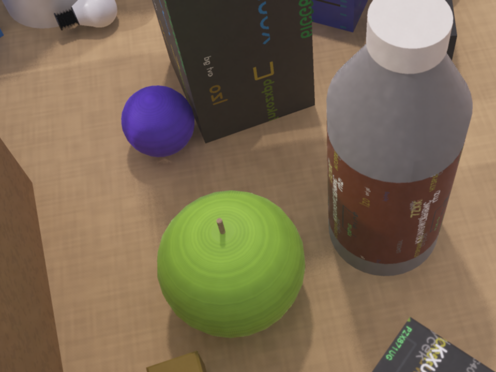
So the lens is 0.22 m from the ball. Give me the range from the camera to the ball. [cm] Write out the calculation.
Depth ≈ 22.0 cm, as given
So the depth is 22.0 cm.
